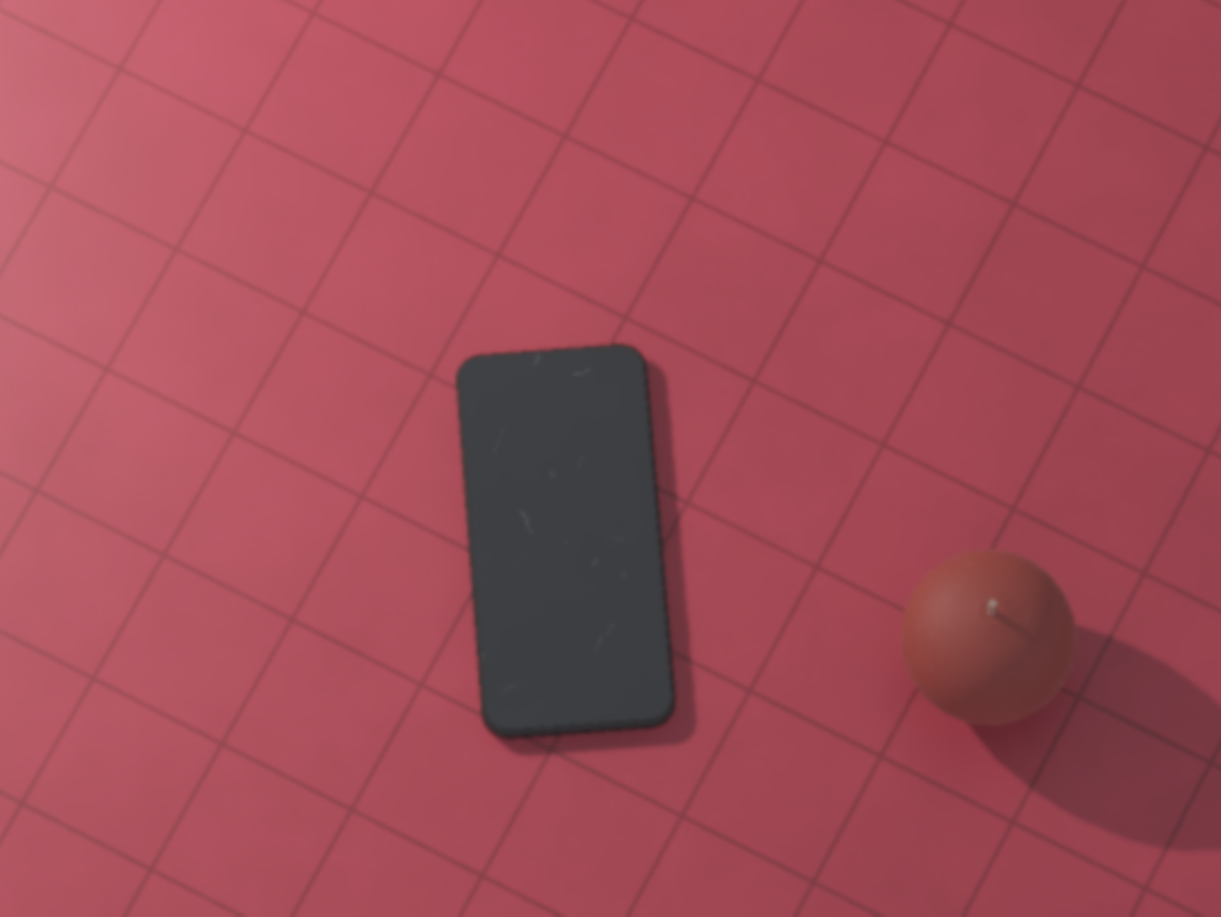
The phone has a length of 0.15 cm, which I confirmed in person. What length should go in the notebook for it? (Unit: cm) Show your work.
0.15 cm can't be right, so I'll go by the picture.
Distance ≈ 306.8 cm
Endpoints: (550, 348), (580, 733)
Size in the image = √((580 - 550)² + (733 - 348)²) = 386 px
Focal length ≈ 8430 px
Physical size = distance · size in the image / focal length = 306.8 · 386 / 8430 = 14.0 cm
